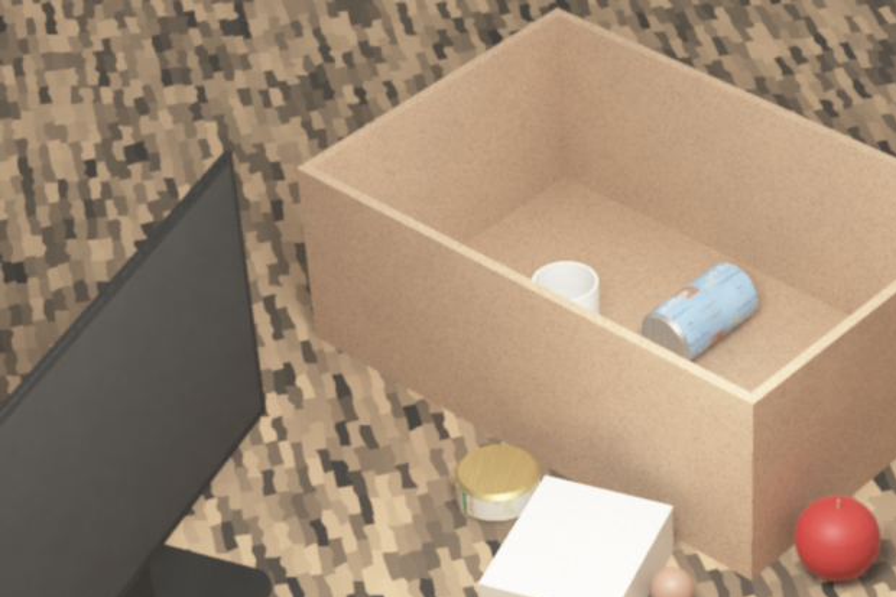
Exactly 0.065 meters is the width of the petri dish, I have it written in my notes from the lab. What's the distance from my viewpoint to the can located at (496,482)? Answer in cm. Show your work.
True size ≈ 8.3 cm
Opposite edges: (455, 482), (539, 482)
Size in the image = 539 − 455 = 84 px
Focal length ≈ 2820 px
Distance from the camera = focal length × true size / size in the image = 2820 × 8.3 / 84 = 278.6 cm
